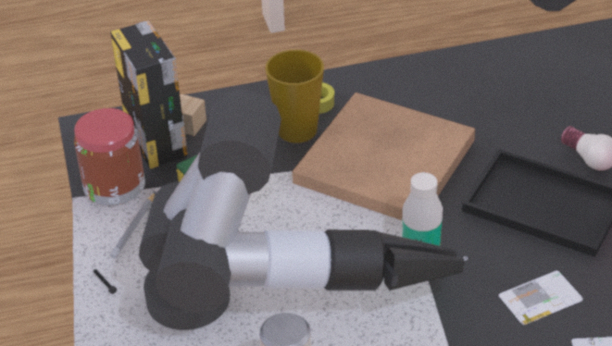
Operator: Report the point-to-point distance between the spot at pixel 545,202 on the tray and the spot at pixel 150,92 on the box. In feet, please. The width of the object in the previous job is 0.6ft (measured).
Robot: 1.7
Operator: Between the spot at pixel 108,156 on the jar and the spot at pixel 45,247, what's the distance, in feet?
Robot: 4.2
